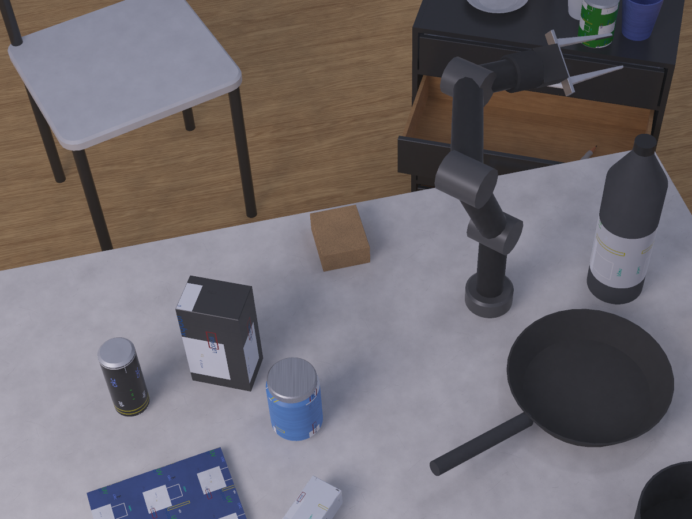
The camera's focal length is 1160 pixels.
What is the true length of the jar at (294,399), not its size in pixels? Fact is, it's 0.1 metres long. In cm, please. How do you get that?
True span = 10.0 cm (from the question)
No estimate is needed, so the answer is 10.0 cm.
